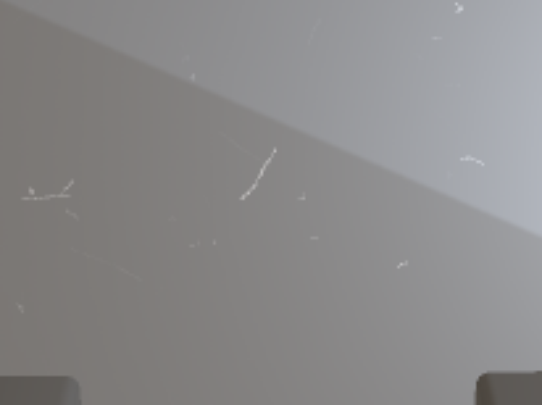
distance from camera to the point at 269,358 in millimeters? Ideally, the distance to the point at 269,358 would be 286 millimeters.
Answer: approximately 321 millimeters
